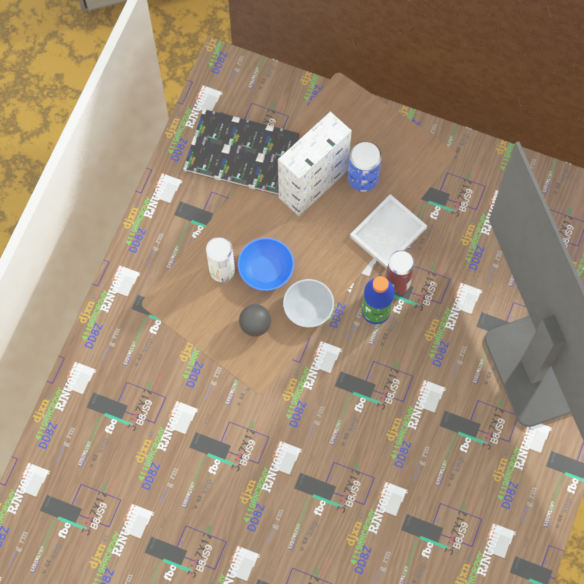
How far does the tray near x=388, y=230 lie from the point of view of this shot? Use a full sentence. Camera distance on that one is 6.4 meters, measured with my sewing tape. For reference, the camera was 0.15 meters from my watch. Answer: The depth of the tray near x=388, y=230 is 6.4 meters.
